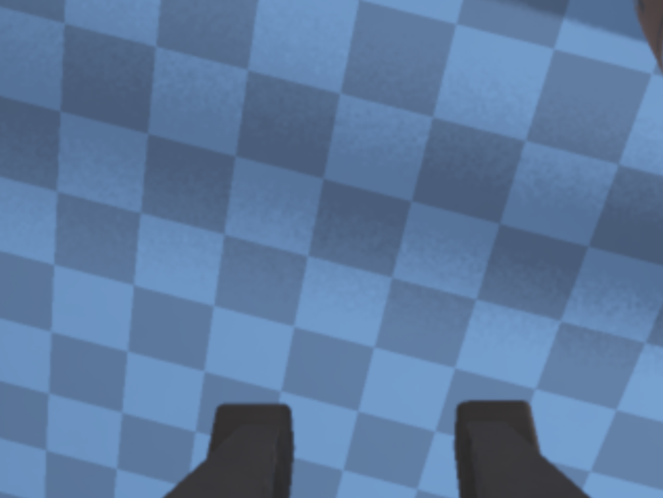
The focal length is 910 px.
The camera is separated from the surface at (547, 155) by 326 millimeters.
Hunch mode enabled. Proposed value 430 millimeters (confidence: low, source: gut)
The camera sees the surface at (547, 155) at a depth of 326 millimeters.
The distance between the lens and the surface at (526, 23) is 306 millimeters.
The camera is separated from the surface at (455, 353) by 372 millimeters.
